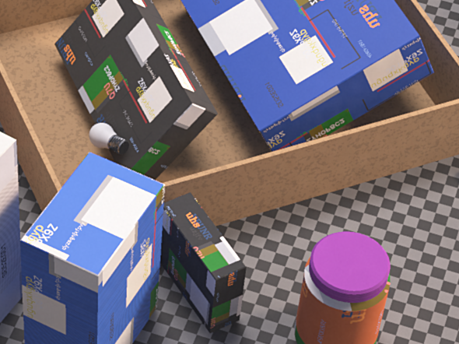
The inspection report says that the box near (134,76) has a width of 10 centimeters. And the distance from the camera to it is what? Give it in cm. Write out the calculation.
Actual span ≈ 10.0 cm, as given
Edges: (85, 105), (179, 50)
Apparent span = √((179 - 85)² + (105 - 50)²) = 109 px
Focal length ≈ 1620 px
Distance = focal length · actual span / apparent span = 1620 · 10.0 / 109 = 148.6 cm
